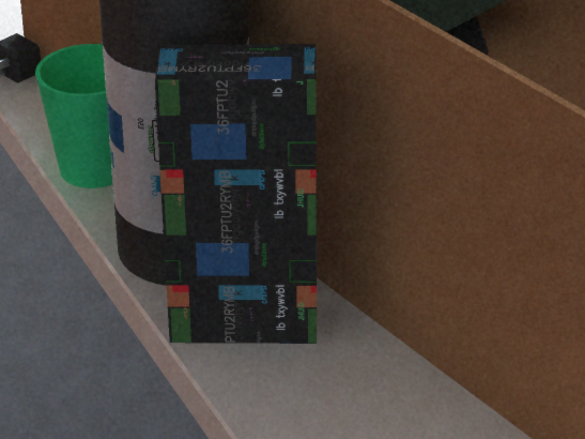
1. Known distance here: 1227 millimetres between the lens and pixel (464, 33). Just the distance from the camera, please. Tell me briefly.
In camera coordinates, pixel (464, 33) has a depth of 1227 millimetres.
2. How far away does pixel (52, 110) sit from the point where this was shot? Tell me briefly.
Relative to the camera, pixel (52, 110) sits at a depth of 1074 millimetres.
